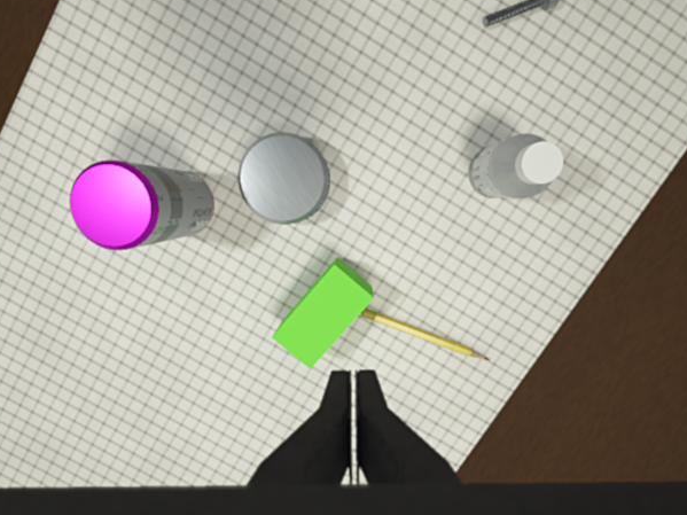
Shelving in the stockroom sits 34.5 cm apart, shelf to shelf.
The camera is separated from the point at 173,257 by 42.2 cm.
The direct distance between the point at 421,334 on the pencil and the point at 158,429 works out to 31.1 cm.
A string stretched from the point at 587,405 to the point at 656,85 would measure 136.7 cm.
